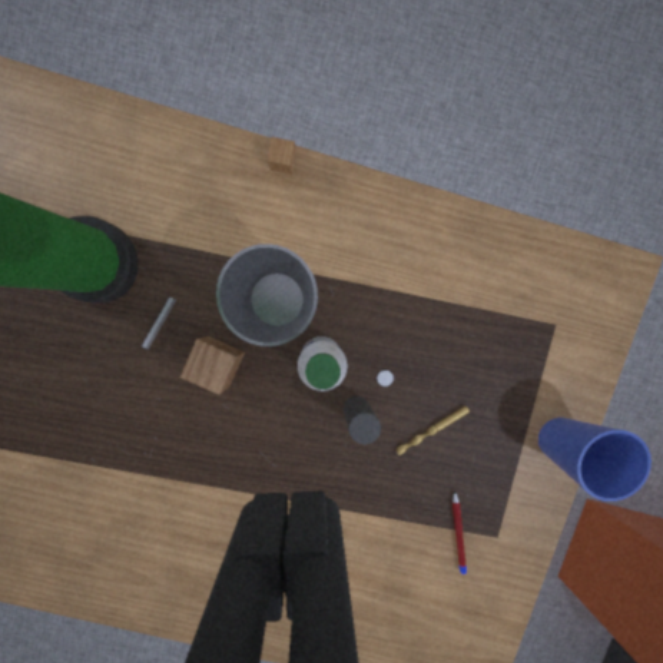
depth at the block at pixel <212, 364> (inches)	14
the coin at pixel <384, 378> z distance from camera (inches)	15.9
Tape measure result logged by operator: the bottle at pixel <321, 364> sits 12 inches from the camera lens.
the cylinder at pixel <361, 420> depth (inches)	13.7
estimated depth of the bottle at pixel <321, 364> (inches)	12
